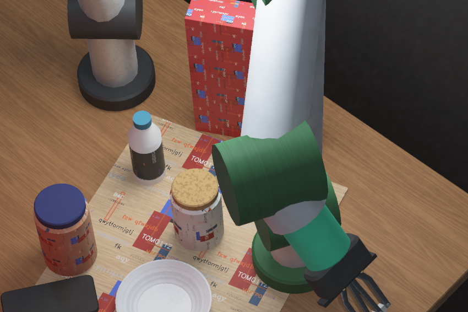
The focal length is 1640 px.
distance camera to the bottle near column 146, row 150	2.7 metres
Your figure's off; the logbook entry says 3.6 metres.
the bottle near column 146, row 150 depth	3.6 metres
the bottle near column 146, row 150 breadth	0.07 metres
